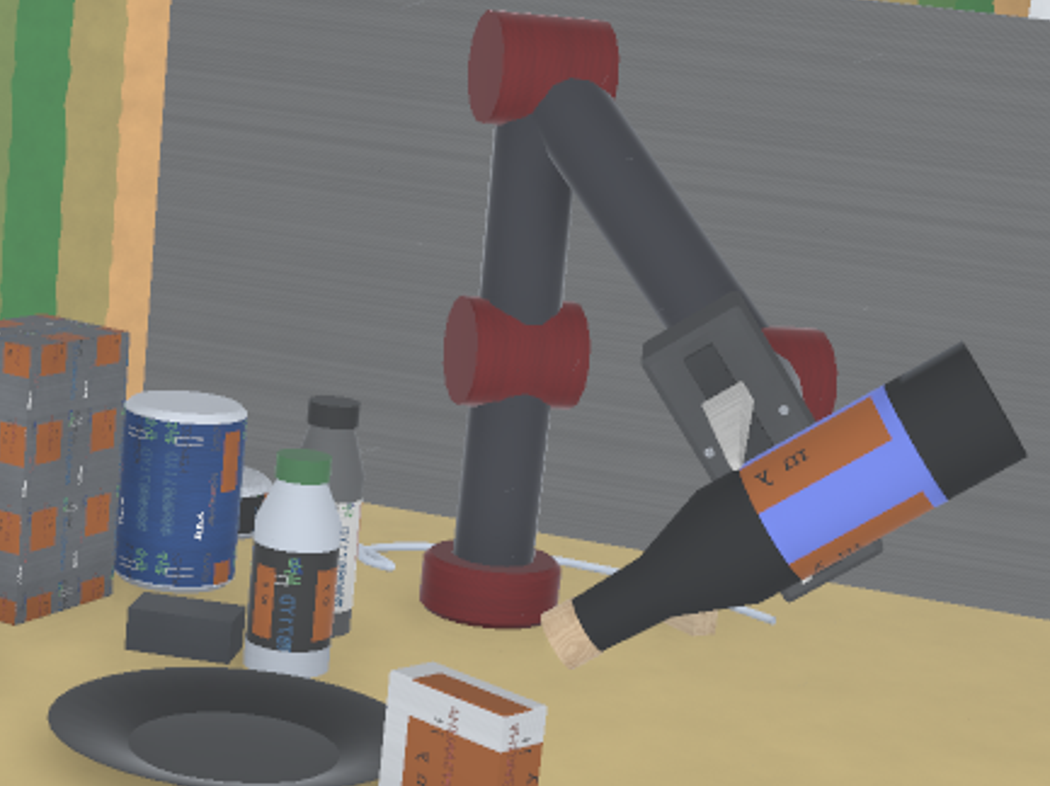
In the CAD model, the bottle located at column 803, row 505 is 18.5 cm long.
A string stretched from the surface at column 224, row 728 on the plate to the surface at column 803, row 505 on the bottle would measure 26 cm.
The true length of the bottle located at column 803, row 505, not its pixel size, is 18.5 cm.
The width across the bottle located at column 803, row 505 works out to 4.6 cm.
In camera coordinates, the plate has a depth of 100.3 cm.
